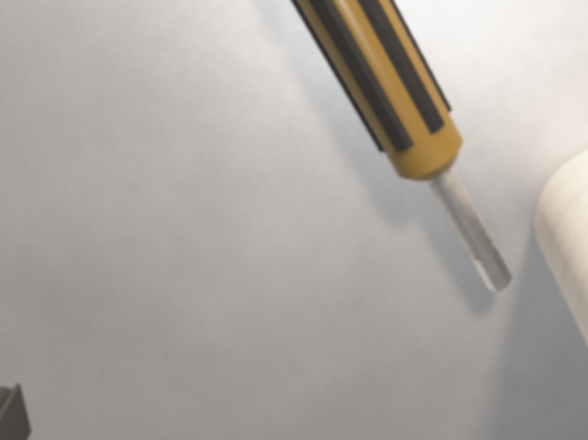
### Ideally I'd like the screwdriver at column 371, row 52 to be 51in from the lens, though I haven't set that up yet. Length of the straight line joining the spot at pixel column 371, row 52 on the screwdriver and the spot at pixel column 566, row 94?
Roughly 1.9in

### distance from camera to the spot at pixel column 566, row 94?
Roughly 7in

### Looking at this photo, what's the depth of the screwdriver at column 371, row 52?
Roughly 6.3in

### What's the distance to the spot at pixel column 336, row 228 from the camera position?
Roughly 7.7in

